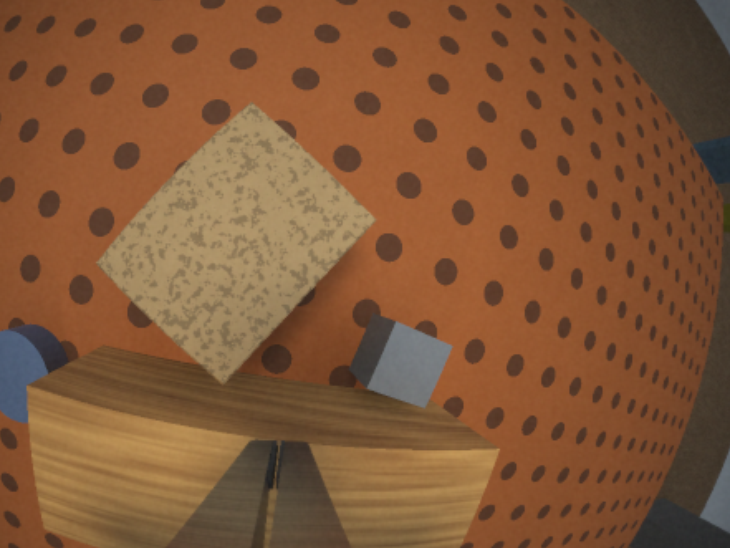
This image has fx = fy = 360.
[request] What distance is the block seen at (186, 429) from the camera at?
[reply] roughly 8.7 cm
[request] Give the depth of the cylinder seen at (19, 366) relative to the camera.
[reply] roughly 10.3 cm
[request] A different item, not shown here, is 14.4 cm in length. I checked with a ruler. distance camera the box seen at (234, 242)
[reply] roughly 11.3 cm
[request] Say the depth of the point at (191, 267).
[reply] roughly 10.8 cm
